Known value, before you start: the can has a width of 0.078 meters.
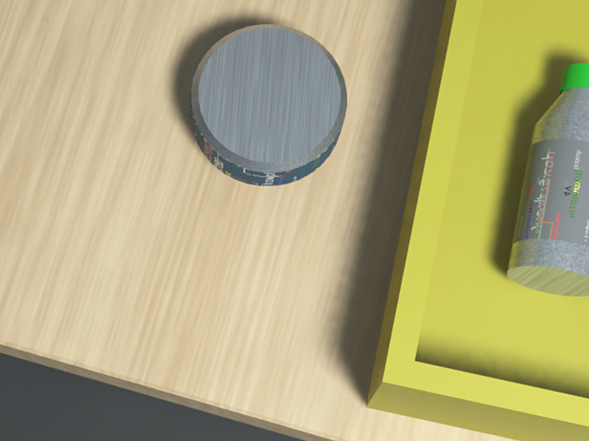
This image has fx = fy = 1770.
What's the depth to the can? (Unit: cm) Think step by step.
Real span ≈ 7.8 cm, as given
Endpoints: (190, 105), (346, 105)
Apparent span = 346 - 190 = 156 px
Depth = focal length · real span / apparent span = 1770 · 7.8 / 156 = 88.5 cm
